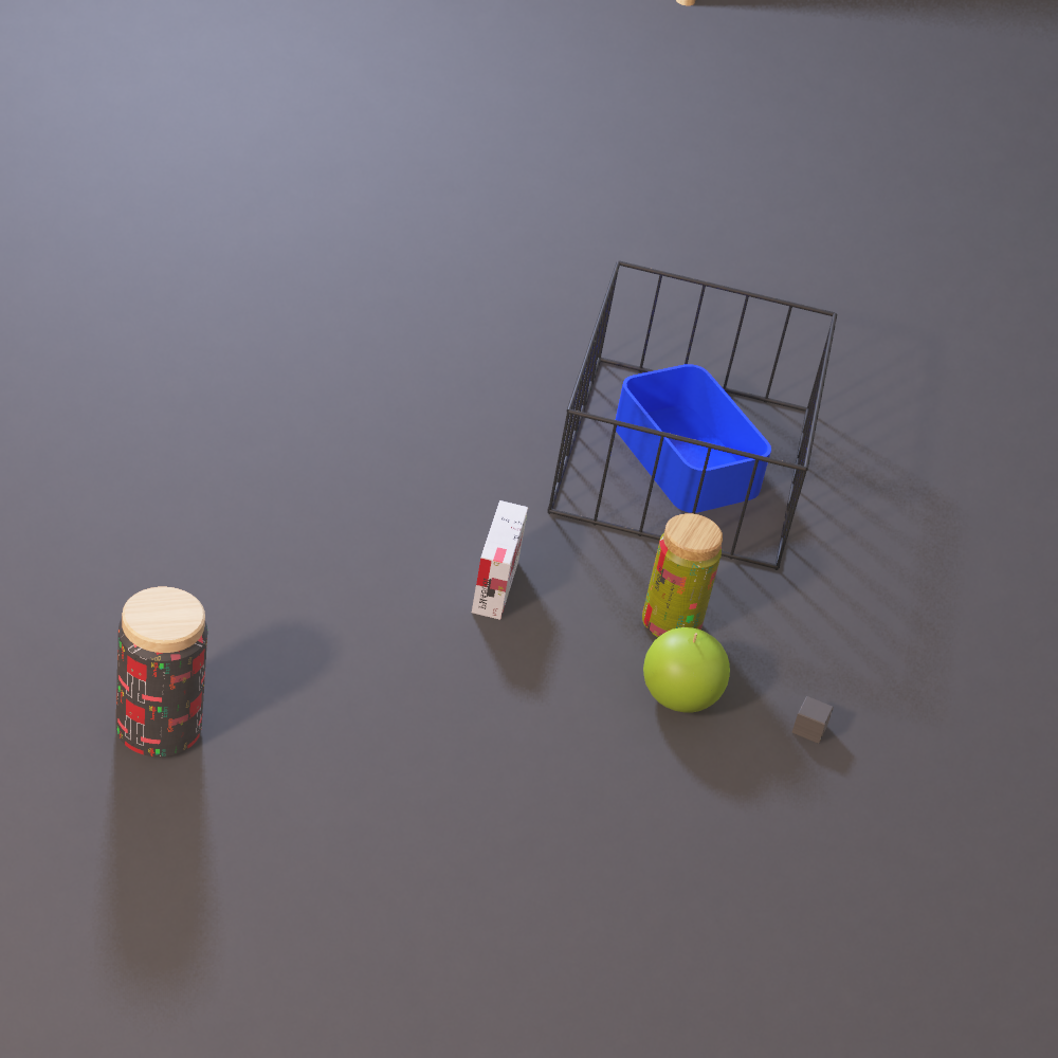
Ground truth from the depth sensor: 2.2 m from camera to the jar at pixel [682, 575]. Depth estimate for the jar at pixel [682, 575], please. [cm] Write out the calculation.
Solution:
Distance from the camera = 220.0 cm (your figure)
No estimate is needed, so the answer is 220.0 cm.
